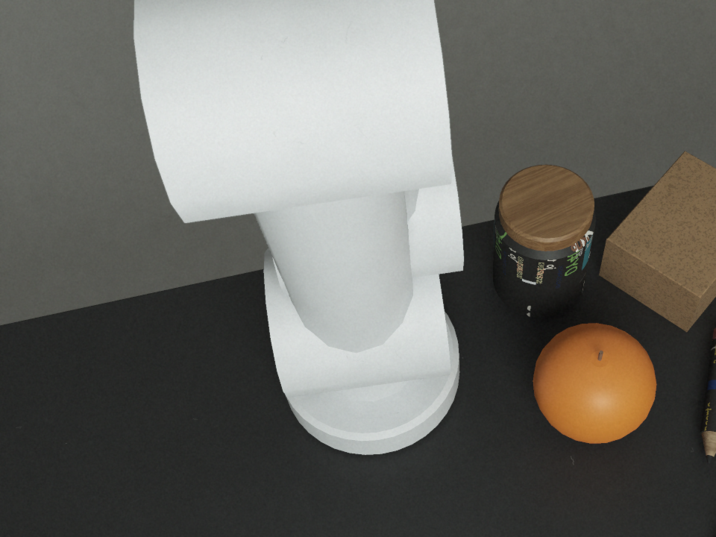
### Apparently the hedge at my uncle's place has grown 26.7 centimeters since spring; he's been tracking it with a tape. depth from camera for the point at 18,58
196.2 centimeters

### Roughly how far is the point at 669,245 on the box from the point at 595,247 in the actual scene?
7.6 centimeters

